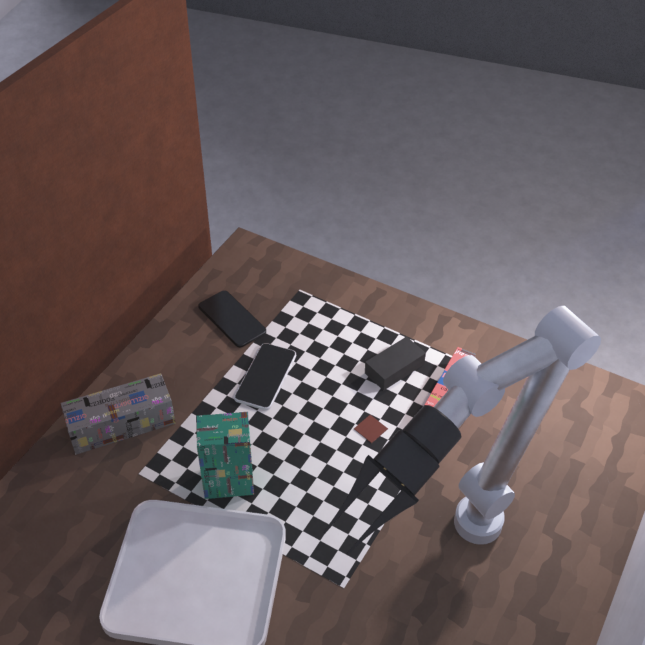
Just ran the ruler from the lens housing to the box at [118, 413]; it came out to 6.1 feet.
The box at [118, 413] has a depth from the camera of 6.1 feet.
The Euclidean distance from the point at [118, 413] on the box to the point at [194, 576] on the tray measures 1.2 feet.
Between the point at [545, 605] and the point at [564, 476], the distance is 1 foot.
